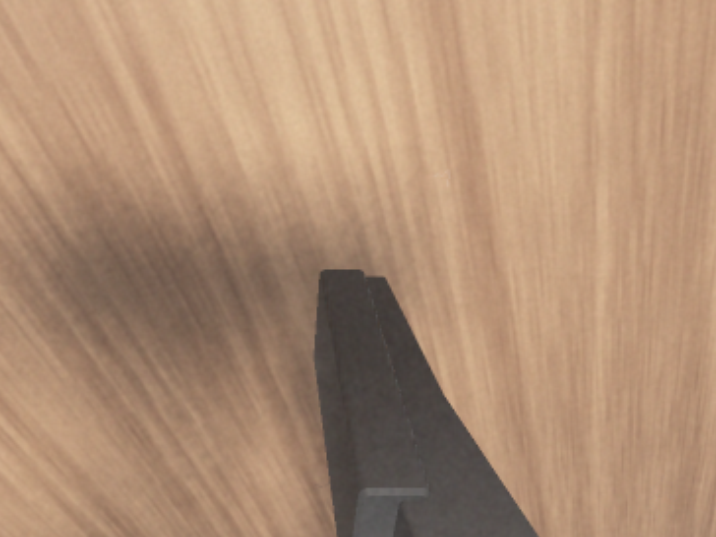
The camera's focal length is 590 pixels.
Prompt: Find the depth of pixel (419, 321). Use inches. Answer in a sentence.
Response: It's roughly 5.8in from the lens.

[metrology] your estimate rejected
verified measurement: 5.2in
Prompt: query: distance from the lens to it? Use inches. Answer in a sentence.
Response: It's 5.2in away.

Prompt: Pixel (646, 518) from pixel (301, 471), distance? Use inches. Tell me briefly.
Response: Straight line: 5.1in.

